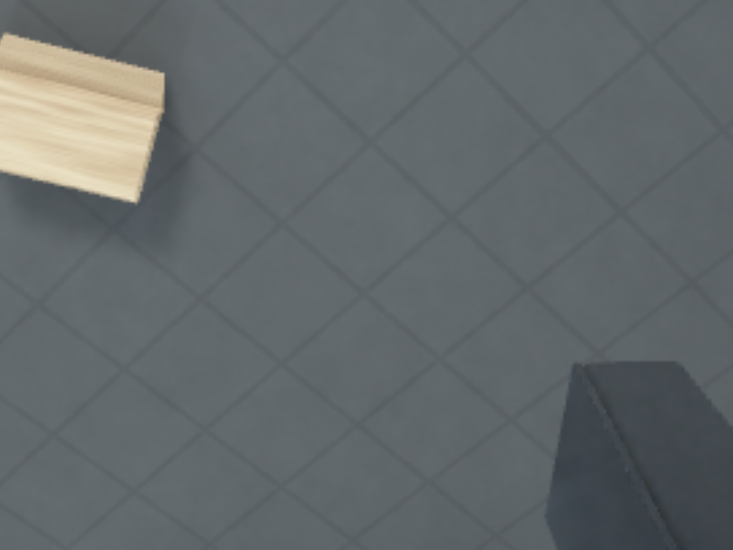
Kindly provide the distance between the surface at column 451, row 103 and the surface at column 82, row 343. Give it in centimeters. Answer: Approx. 11.5cm.
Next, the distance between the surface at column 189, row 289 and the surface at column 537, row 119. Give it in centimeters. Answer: Approx. 9.7cm.
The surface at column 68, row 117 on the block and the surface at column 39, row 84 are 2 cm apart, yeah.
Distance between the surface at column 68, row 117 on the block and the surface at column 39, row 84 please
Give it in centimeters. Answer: 2cm.
